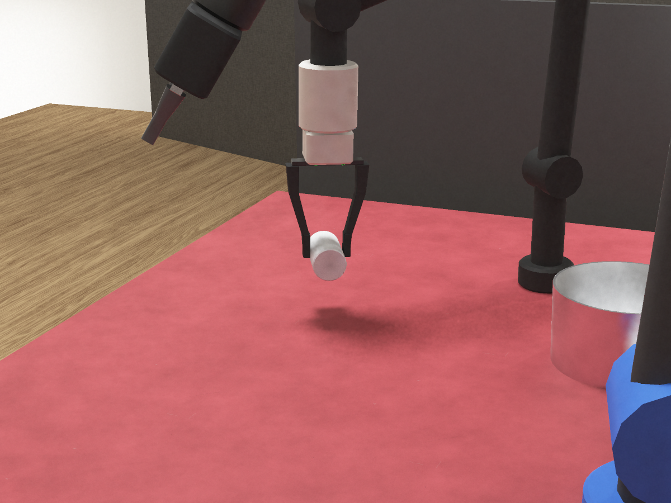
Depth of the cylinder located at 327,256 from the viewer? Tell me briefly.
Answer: Depth: 135.9 cm.
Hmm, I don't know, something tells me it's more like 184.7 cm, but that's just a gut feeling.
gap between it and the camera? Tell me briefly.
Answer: Depth: 135.9 cm.
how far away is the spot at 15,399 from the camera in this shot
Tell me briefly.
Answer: Around 120.8 cm.
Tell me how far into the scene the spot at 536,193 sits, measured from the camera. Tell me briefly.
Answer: About 147.6 cm.
